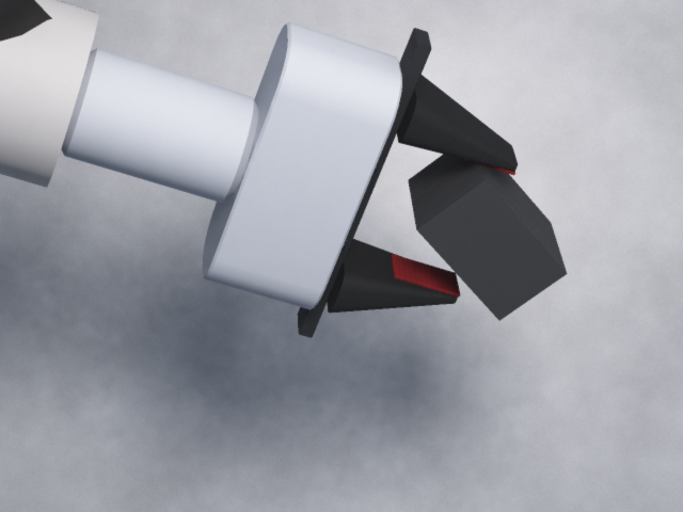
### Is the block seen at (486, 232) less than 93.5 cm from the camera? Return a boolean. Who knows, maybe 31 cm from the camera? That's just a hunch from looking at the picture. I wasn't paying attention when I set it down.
true

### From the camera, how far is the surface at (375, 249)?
~70.2 cm

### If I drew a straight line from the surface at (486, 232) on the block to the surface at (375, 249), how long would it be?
~5.6 cm

